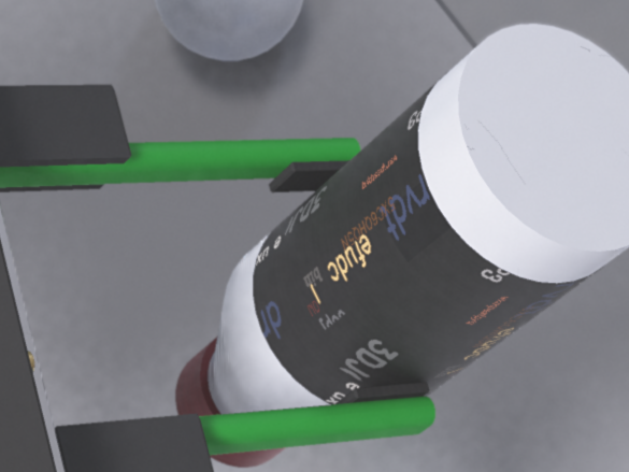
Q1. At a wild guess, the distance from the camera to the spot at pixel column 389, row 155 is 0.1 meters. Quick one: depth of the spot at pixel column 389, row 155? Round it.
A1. Roughly 0.54 meters

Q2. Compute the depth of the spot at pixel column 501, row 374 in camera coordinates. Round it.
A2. Roughly 0.78 meters

